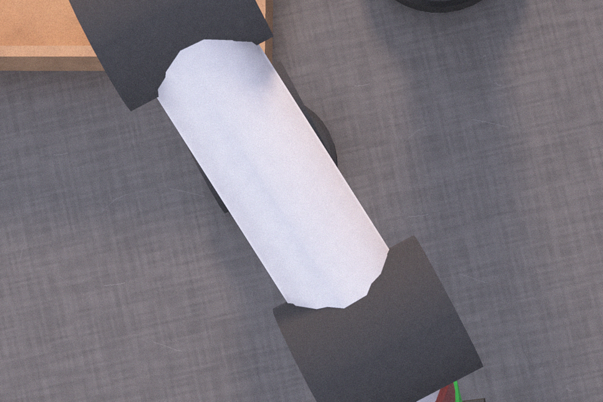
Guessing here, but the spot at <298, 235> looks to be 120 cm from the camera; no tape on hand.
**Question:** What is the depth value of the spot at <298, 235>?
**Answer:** 112.8 cm

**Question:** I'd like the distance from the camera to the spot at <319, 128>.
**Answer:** 170.9 cm

